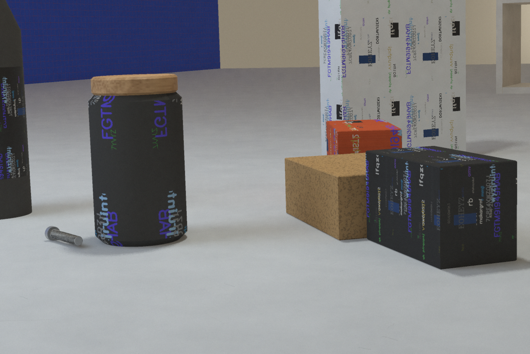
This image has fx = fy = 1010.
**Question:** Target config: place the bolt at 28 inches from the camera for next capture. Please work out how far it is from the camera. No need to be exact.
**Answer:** About 34 inches

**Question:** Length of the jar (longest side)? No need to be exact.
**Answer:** About 6 inches

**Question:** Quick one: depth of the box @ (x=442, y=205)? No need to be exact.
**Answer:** About 29 inches

